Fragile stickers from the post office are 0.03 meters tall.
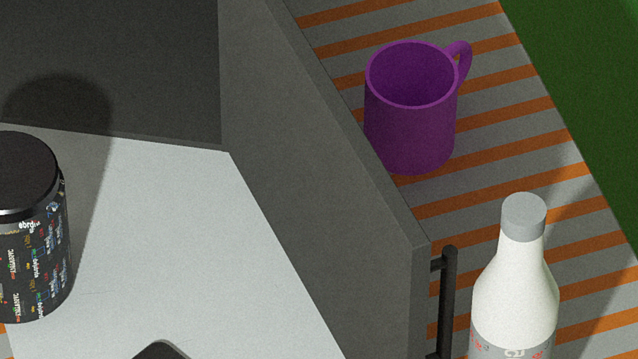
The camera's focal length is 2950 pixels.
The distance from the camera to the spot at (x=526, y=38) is 2.98 meters.
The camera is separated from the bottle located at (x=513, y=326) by 2.01 meters.
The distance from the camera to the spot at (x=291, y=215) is 2.18 meters.
